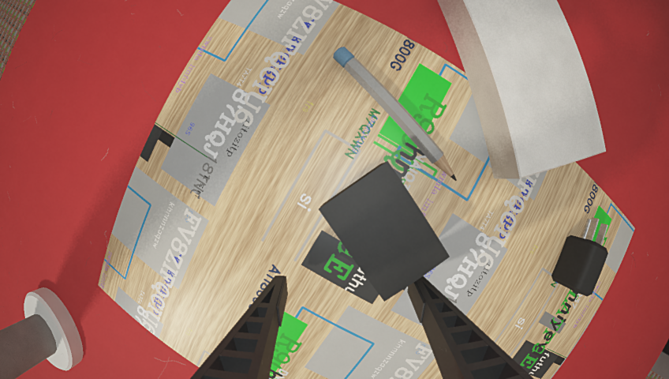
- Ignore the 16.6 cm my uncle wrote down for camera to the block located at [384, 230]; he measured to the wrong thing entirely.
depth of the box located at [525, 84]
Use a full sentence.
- The range from the camera to the box located at [525, 84] is 13.2 cm.
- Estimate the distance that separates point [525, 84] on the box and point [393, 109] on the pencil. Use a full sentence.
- The segment joining point [525, 84] on the box and point [393, 109] on the pencil has a length of 7.9 cm.
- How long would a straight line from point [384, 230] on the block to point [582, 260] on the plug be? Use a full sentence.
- Going straight from point [384, 230] on the block to point [582, 260] on the plug covers 13.9 cm.
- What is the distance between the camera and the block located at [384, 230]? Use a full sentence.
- The camera is separated from the block located at [384, 230] by 13.9 cm.
